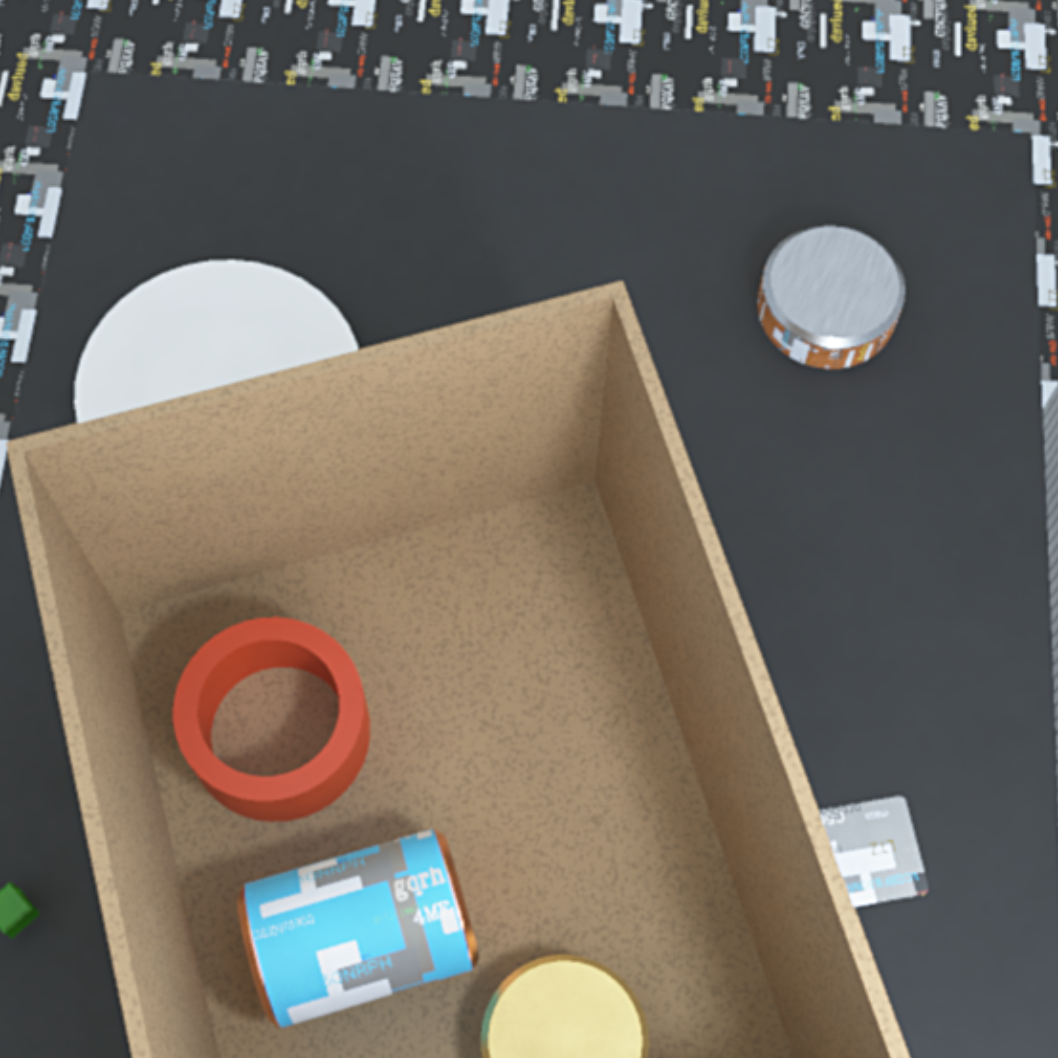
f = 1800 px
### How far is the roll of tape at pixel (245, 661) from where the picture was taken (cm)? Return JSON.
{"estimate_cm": 99.2}

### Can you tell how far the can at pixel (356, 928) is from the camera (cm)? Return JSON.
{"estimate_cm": 88.6}

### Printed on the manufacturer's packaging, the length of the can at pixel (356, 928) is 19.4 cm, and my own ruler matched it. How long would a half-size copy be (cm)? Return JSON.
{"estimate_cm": 9.7}

